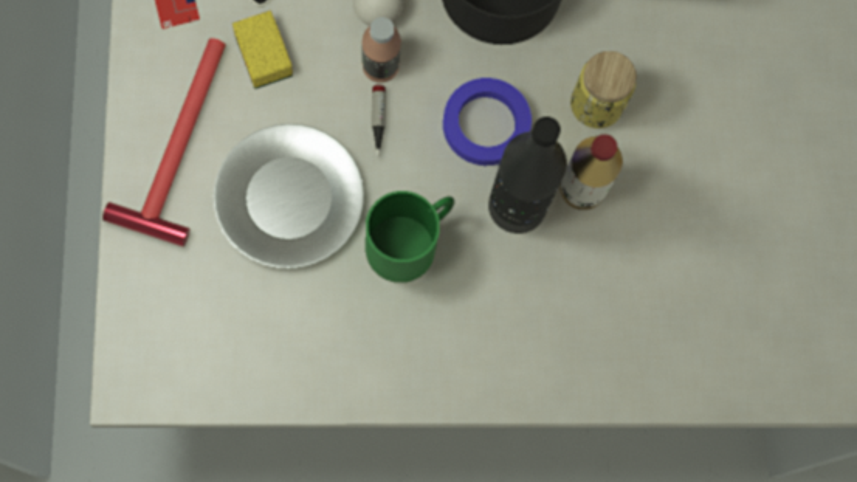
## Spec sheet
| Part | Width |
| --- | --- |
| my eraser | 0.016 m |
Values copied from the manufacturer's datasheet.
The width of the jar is 0.07 m.
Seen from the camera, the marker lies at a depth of 1.8 m.
